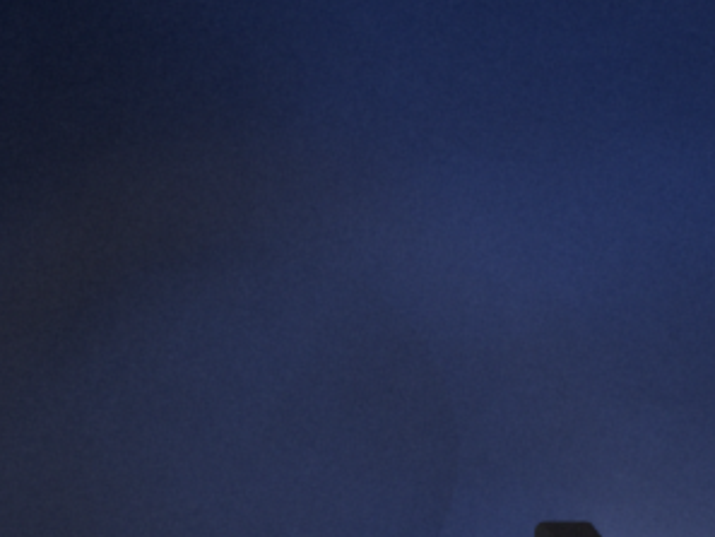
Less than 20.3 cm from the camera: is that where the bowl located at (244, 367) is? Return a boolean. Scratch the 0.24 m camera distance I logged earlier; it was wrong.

True

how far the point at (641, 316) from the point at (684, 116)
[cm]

approx 3.8 cm

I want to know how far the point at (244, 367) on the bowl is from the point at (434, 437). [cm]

Close to 3.6 cm.

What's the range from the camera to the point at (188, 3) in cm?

It's roughly 13.1 cm from the lens.

